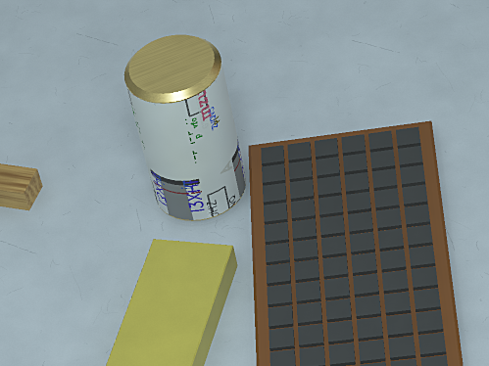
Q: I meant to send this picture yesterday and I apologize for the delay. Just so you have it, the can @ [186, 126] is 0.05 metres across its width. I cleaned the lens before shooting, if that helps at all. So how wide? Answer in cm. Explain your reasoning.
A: Physical span: about 5.0 cm, as given
There's nothing to calculate: the width is 5.0 cm.
